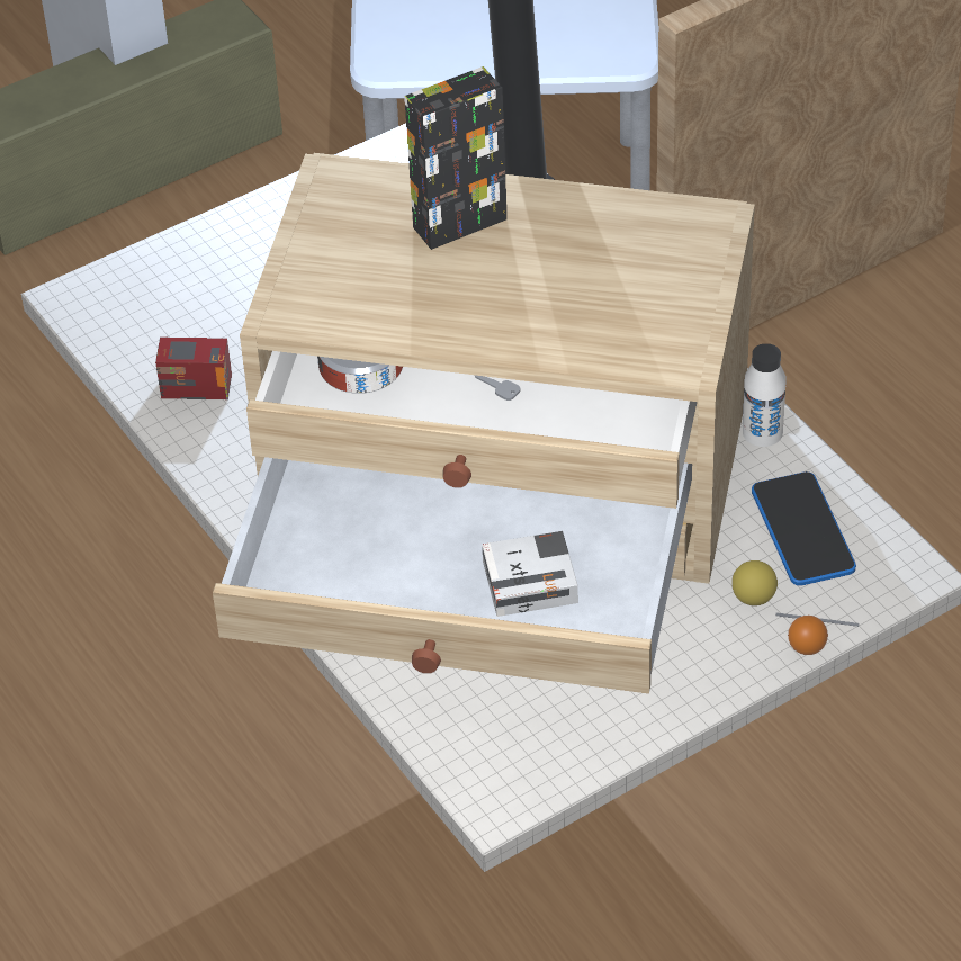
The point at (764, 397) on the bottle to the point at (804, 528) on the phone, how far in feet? ~0.5 ft
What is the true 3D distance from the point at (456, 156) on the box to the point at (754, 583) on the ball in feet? ~1.7 ft
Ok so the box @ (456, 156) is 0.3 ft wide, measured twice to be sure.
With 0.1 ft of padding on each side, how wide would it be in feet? 0.5 ft
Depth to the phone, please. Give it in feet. ~9.8 ft
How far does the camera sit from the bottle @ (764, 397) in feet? ~9.9 ft
